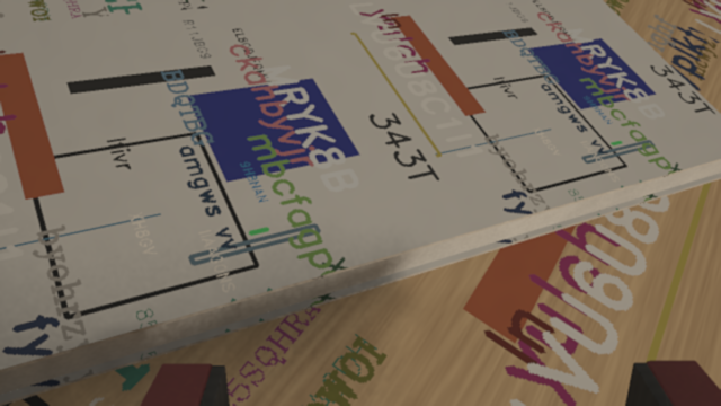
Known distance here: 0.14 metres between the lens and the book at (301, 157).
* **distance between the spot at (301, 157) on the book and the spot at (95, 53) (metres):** 0.05
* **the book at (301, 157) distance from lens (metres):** 0.14
